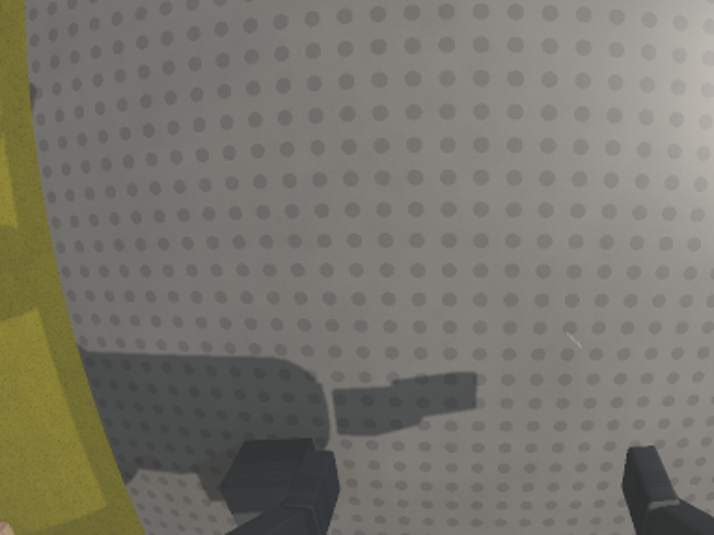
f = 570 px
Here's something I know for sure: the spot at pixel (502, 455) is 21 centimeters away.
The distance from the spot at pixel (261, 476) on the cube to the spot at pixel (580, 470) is 12.6 centimeters.
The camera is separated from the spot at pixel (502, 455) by 21 centimeters.
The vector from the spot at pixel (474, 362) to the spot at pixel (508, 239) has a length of 4.7 centimeters.
